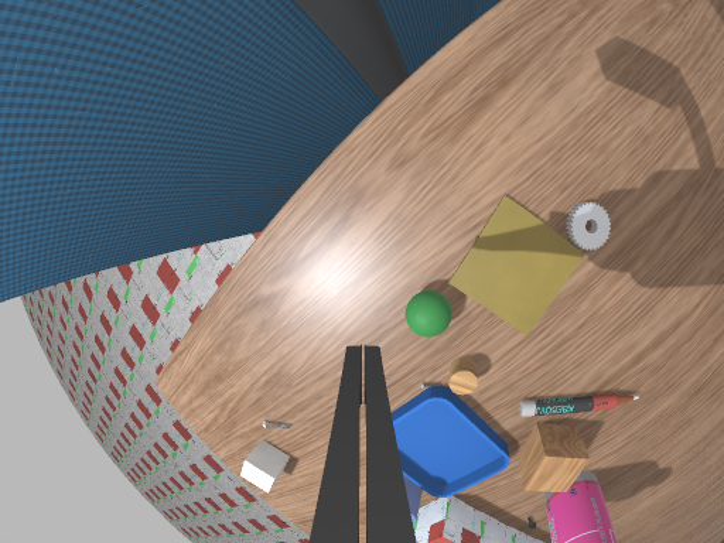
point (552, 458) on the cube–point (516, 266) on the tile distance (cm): 17
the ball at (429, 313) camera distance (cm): 22
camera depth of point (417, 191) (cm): 24
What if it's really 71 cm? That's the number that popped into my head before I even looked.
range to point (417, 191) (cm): 24
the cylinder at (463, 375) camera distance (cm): 24
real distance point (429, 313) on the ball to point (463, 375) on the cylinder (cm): 6
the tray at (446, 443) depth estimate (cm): 28
